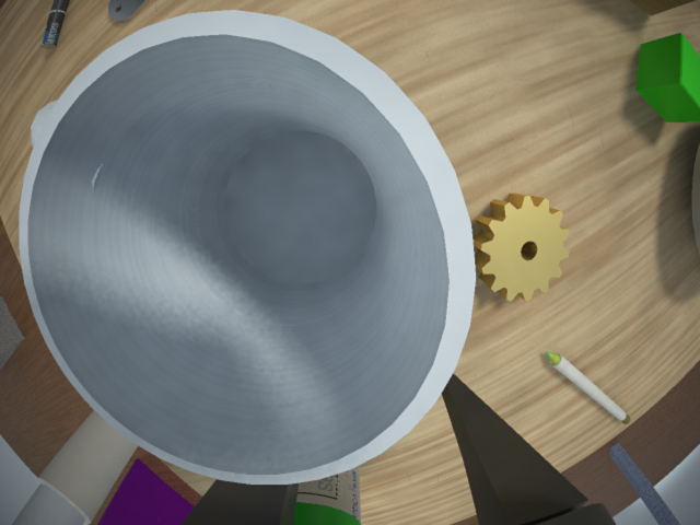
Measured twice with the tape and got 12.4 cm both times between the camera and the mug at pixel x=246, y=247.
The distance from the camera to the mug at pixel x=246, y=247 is 12.4 cm.
